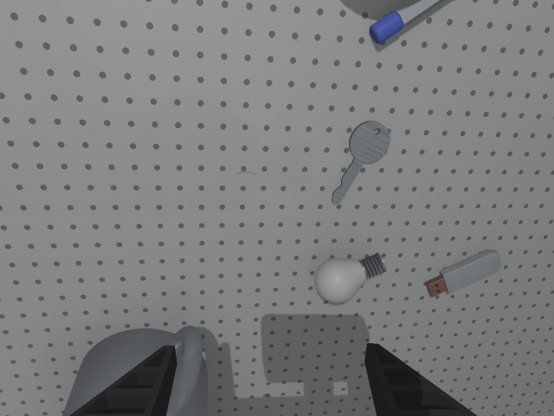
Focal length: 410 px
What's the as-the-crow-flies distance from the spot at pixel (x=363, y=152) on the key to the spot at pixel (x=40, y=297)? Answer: around 214 millimeters
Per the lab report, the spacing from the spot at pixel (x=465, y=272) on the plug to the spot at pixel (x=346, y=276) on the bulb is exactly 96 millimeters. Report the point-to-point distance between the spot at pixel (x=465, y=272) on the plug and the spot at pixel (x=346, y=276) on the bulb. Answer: 96 millimeters
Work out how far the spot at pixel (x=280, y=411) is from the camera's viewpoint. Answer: around 324 millimeters
